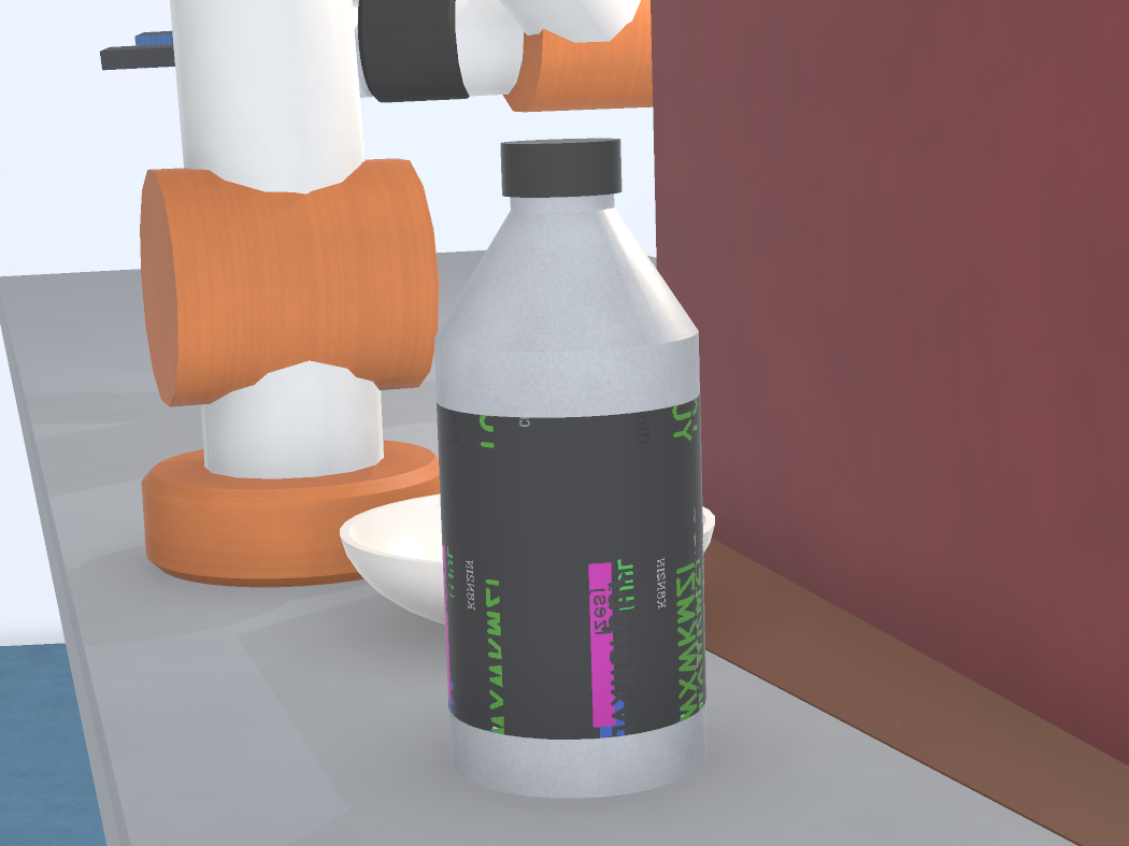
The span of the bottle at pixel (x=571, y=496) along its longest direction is 0.161 meters.
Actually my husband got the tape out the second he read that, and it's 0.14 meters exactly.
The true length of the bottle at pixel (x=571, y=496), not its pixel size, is 0.14 meters.
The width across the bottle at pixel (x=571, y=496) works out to 0.057 meters.
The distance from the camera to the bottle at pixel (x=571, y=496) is 0.453 meters.
